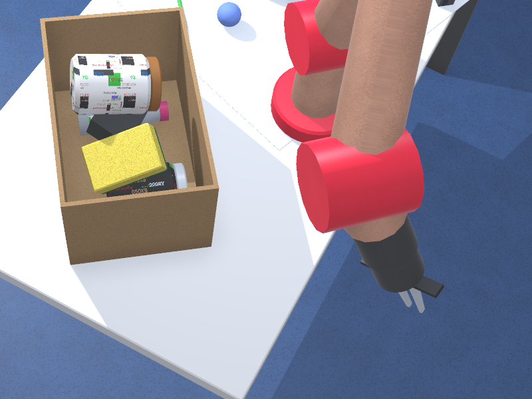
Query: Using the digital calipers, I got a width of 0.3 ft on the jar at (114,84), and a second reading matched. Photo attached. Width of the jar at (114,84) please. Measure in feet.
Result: No need to estimate: it's 0.3 ft.
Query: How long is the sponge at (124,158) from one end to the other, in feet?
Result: 0.4 ft end to end.
